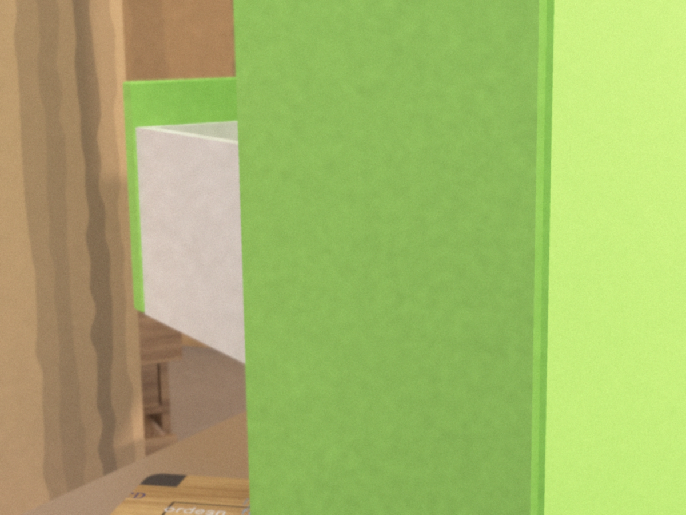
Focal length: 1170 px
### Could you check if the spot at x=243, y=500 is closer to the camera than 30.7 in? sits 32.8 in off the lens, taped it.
No.

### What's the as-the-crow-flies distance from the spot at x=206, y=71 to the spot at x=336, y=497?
From the spot at x=206, y=71 to the spot at x=336, y=497 it is 138.7 in.

